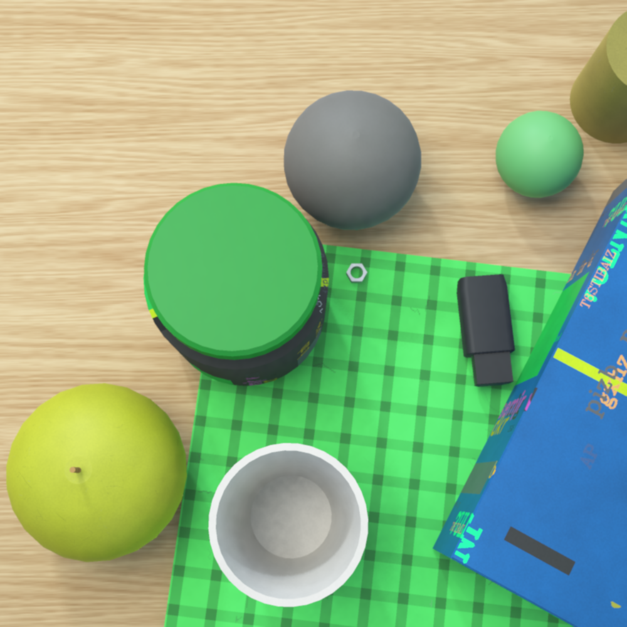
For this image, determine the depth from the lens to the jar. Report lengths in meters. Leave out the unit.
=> 0.385
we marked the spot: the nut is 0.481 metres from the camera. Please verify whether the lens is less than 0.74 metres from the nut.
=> Yes.
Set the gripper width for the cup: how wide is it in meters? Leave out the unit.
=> 0.067
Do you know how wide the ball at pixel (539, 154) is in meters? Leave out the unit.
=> 0.044
